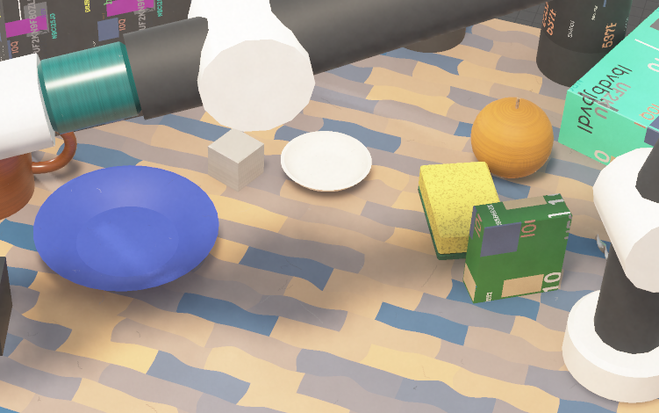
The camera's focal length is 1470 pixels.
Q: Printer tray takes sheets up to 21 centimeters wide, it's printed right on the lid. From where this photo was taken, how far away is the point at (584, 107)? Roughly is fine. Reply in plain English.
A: About 123 centimeters.
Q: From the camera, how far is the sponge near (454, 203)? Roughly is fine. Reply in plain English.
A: The sponge near (454, 203) sits about 116 centimeters away.
